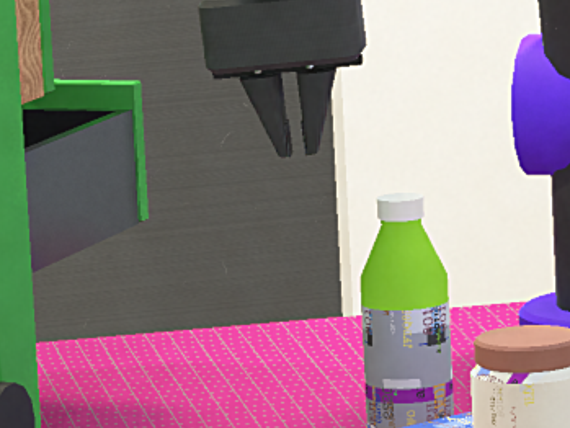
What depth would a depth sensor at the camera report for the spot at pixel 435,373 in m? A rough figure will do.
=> 3 m
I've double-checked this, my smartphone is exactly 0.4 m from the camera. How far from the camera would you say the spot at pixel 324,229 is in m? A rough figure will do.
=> 5.4 m
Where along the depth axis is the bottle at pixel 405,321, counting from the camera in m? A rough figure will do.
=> 3 m
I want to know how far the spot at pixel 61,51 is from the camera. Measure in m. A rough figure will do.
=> 5.3 m
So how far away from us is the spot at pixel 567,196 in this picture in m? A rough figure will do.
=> 3.2 m
